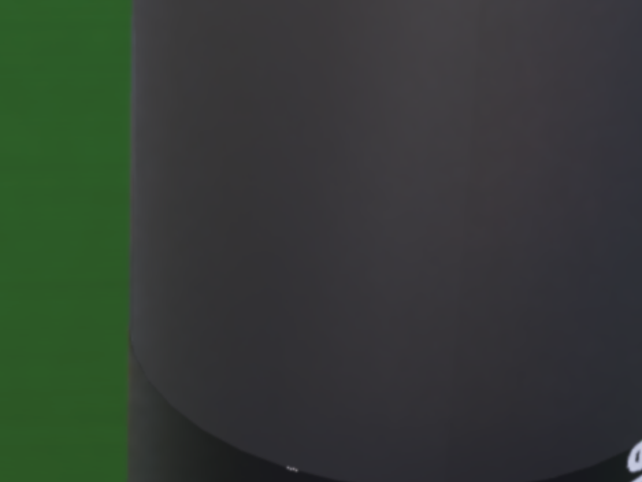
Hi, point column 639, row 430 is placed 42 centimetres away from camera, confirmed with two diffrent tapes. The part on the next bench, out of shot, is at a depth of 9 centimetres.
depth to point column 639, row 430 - 42 centimetres
